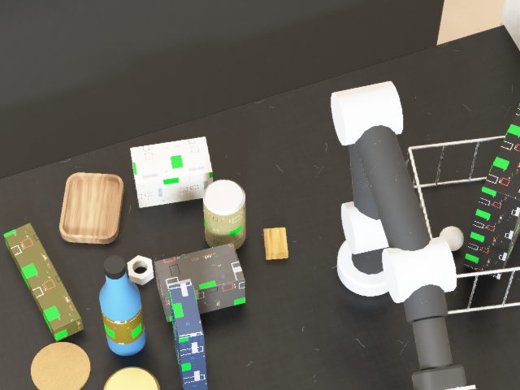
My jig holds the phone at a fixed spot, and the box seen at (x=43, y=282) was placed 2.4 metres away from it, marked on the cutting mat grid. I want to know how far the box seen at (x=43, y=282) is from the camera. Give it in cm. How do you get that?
Depth = 240.0 cm (as stated)
So the depth is 240.0 cm.
